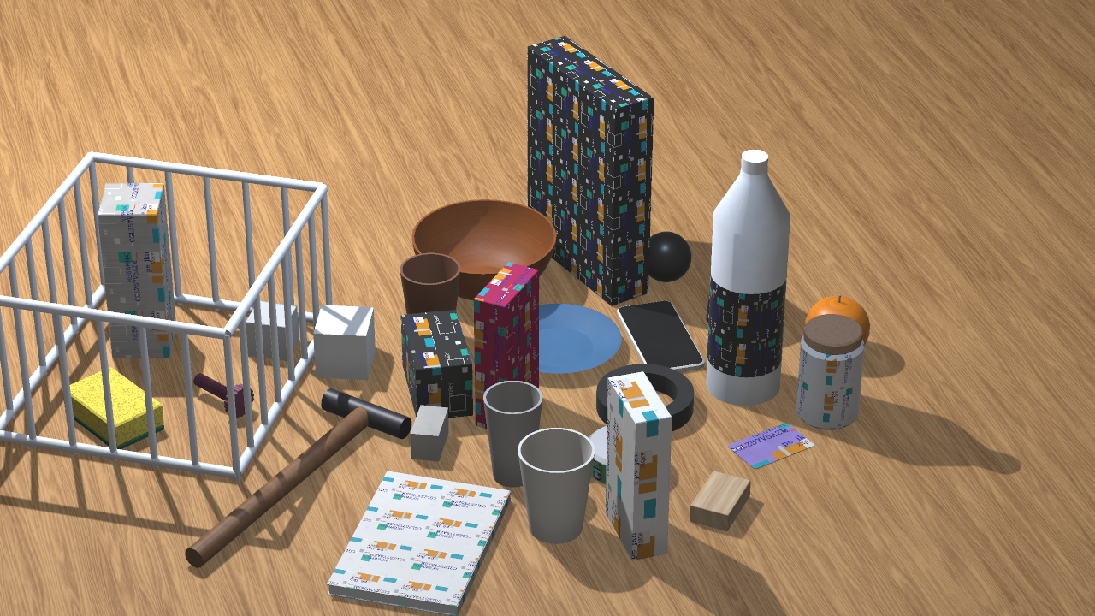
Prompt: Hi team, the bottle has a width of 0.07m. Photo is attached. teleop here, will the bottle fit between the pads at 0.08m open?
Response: Yep.

